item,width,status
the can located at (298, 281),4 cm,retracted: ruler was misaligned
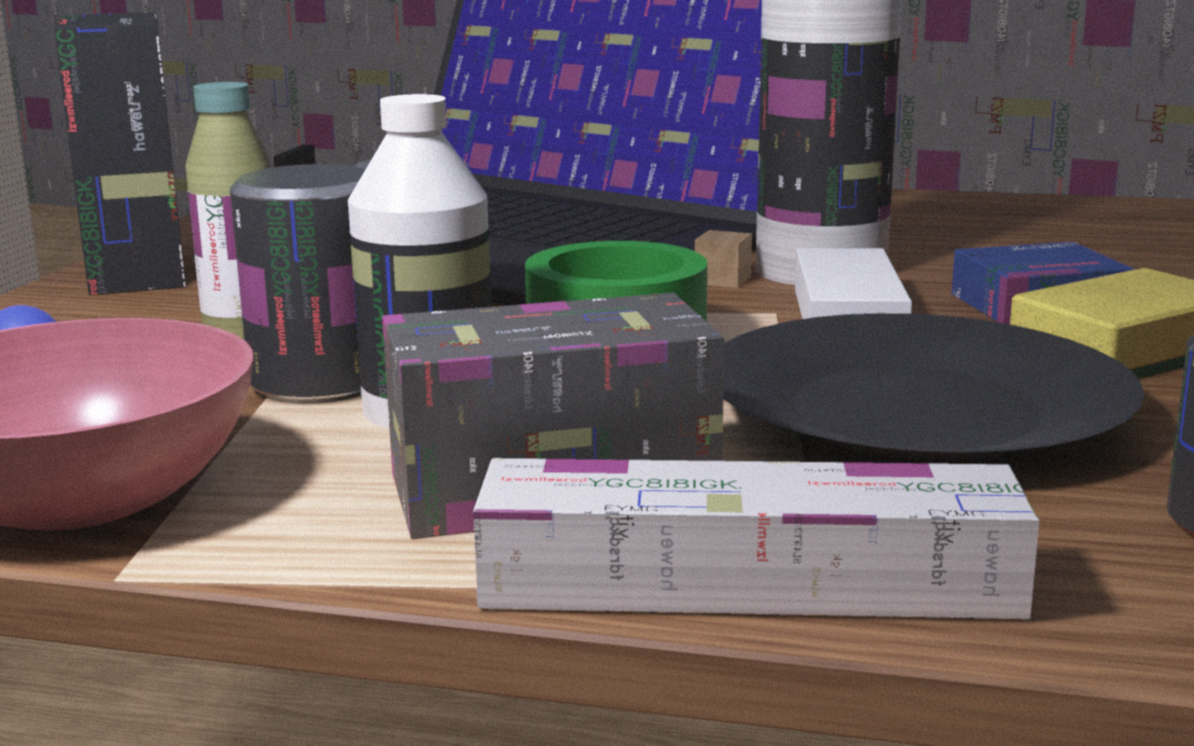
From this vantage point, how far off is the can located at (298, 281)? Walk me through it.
True span ≈ 5.8 cm
Edge pixels: (239, 283), (353, 283)
Apparent span = 353 - 239 = 114 px
Focal length ≈ 1430 px
Distance from the camera = focal length * true span / apparent span = 1430 * 5.8 / 114 = 72.8 cm
